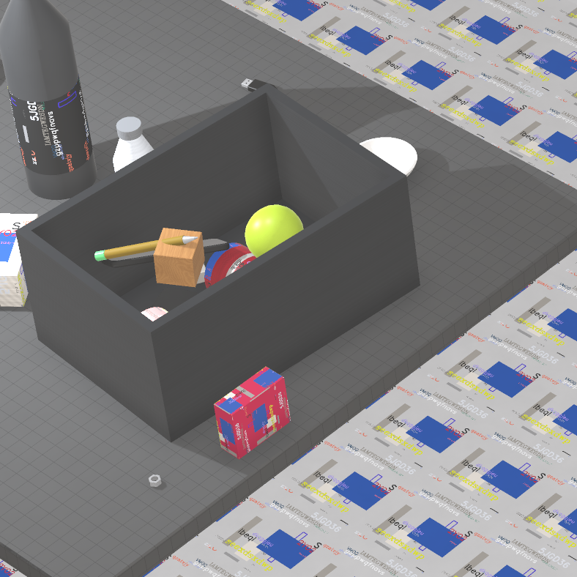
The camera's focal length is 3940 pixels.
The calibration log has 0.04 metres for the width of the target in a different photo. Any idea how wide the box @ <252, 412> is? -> I'd estimate 0.09 metres.
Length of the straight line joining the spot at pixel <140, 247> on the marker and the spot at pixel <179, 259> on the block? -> The distance is about 0.06 metres.
